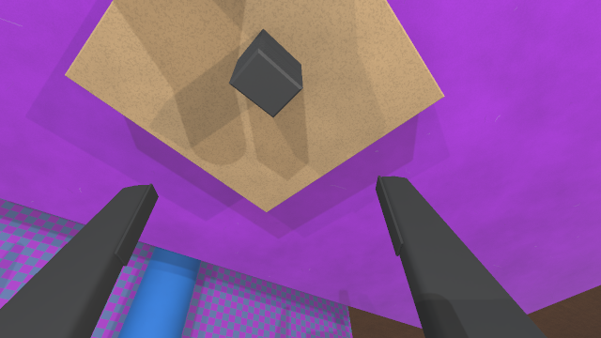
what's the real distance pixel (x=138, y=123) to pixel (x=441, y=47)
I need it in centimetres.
19.2 cm
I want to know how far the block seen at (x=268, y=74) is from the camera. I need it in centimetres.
12.5 cm
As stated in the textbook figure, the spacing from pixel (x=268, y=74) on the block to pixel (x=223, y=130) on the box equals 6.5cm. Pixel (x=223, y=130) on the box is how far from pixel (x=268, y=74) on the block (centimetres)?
6.5 cm
